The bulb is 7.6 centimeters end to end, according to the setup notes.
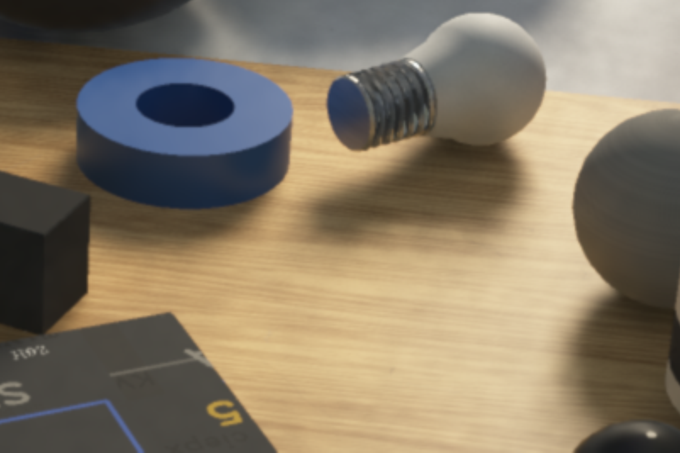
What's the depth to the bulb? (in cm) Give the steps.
True size = 7.6 cm (your figure)
Endpoints: (329, 87), (544, 75)
Apparent size = sqrt((544 - 329)^2 + (87 - 75)^2) = 215 px
Focal length: about 2500 px
Depth = focal length * true size / apparent size = 2500 * 7.6 / 215 = 88.4 cm
